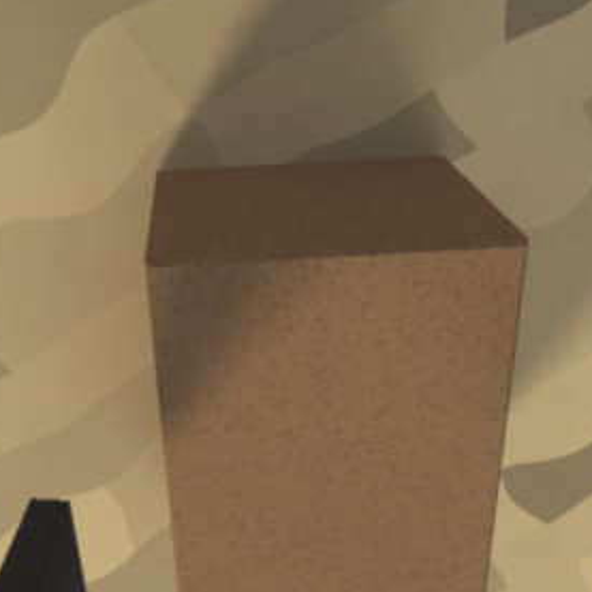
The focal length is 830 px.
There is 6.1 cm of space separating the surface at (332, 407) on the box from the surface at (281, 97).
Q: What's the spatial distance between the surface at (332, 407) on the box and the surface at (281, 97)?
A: 6.1 cm
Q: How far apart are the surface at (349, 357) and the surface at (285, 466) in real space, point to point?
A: 2.2 cm
